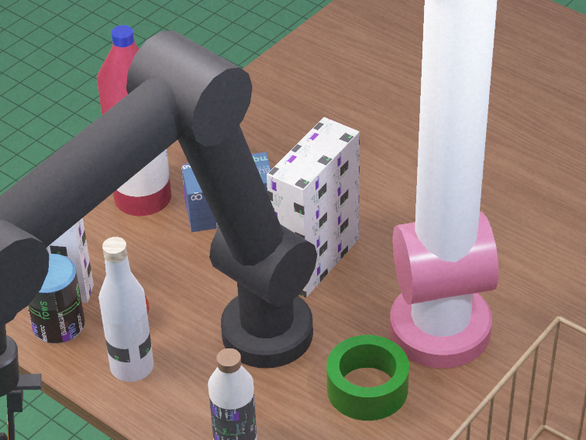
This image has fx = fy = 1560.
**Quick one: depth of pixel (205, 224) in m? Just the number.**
2.32

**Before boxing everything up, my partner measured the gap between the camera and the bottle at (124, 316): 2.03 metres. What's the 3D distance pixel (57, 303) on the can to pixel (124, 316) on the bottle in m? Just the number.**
0.13

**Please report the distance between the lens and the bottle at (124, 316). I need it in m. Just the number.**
2.03

